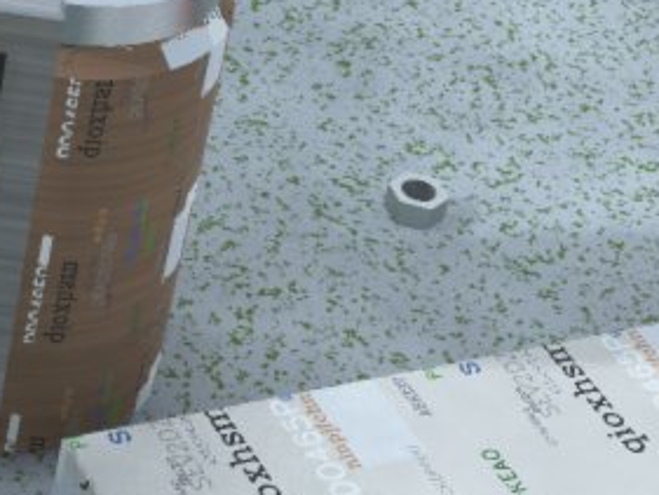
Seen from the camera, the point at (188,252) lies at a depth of 823 mm.
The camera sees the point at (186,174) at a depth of 709 mm.
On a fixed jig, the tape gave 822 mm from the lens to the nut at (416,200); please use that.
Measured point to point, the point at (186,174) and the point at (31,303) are 47 mm apart.
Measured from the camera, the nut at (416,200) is 822 mm away.
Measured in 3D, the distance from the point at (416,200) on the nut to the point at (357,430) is 136 mm.
